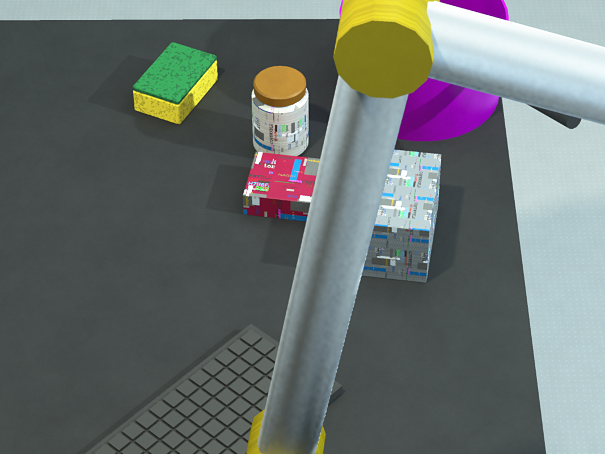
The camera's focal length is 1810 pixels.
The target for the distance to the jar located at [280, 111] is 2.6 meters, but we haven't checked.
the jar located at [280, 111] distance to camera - 2.07 meters.
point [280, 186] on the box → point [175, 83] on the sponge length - 0.22 meters.
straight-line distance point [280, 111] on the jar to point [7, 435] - 0.5 meters.
